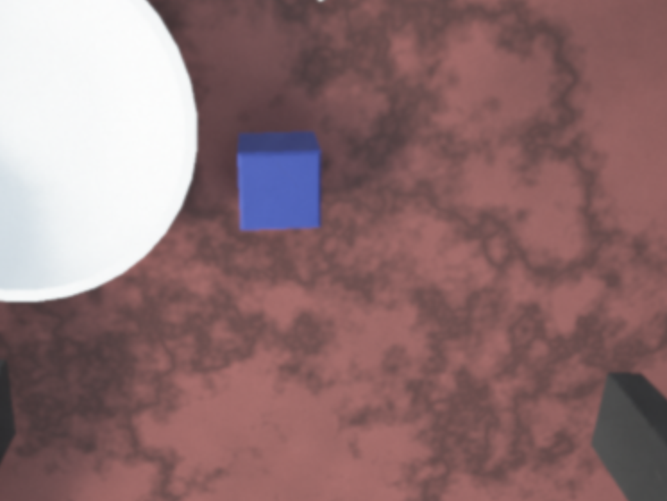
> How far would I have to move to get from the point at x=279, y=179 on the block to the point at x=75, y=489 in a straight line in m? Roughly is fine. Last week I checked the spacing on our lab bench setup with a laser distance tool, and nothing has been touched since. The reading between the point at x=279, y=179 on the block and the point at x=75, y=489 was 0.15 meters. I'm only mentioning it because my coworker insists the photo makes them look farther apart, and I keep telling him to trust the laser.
Based on your figure, 0.15 meters.
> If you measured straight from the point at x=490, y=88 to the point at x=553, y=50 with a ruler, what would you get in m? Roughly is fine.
I get 0.02 meters.
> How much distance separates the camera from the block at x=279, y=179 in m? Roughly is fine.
The camera is 0.18 meters from the block at x=279, y=179.
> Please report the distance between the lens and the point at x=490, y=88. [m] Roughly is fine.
The depth is 0.2 meters.
